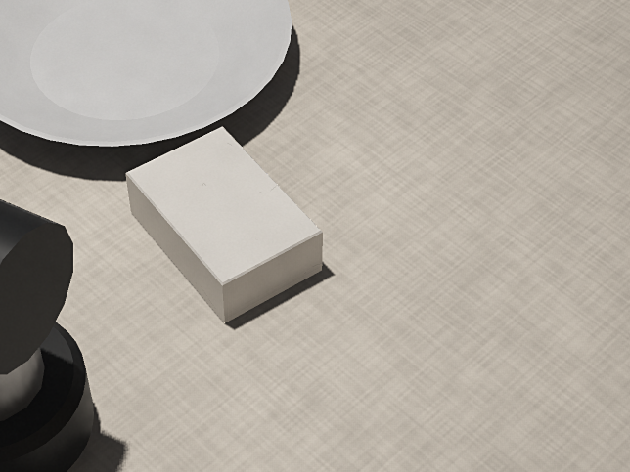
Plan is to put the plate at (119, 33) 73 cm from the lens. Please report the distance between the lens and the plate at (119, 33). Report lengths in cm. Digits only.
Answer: 68.6
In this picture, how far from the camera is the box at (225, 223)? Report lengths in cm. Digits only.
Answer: 57.2
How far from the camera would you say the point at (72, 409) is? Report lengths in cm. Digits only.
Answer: 50.3
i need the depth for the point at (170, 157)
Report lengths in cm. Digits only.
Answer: 59.7
